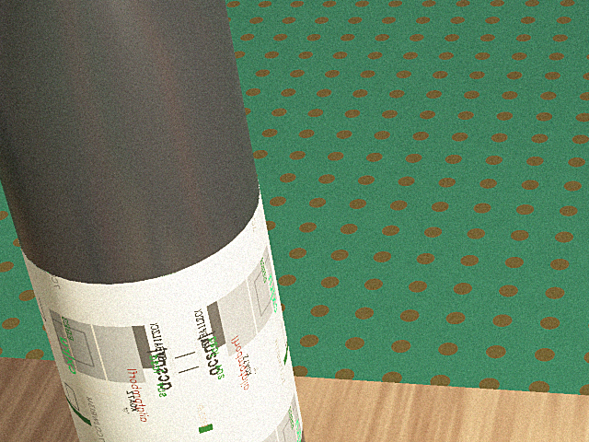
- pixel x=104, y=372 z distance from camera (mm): 525
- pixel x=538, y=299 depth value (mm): 1723
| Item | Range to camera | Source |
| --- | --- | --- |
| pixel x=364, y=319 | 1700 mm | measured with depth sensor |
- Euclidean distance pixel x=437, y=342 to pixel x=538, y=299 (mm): 132
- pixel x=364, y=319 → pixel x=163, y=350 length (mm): 1205
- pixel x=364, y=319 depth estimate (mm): 1700
